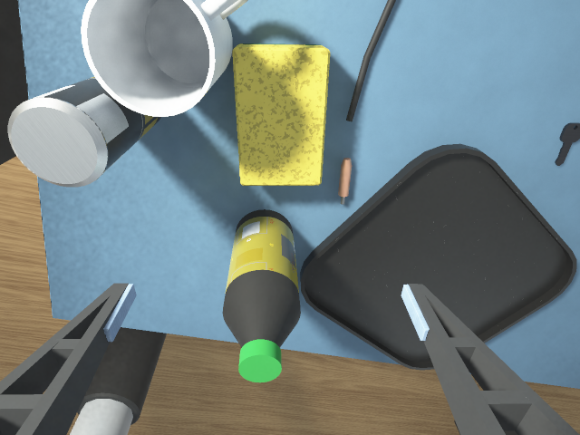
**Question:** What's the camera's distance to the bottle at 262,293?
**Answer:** ~26.8cm

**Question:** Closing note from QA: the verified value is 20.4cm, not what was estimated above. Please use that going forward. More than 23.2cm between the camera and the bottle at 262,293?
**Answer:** no

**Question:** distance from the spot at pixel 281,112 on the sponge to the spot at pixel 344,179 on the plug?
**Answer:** ~7.8cm

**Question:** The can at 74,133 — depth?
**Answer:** ~14.7cm

